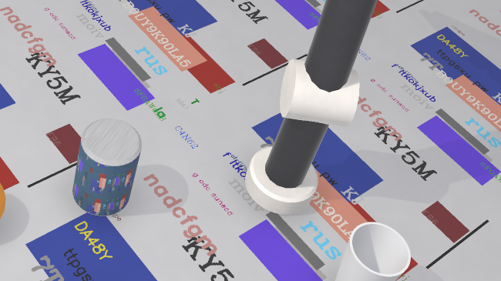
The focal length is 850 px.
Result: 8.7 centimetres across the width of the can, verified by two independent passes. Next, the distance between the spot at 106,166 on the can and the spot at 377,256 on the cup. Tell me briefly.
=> It comes to 43.4 centimetres.
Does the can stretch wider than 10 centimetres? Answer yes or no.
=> No
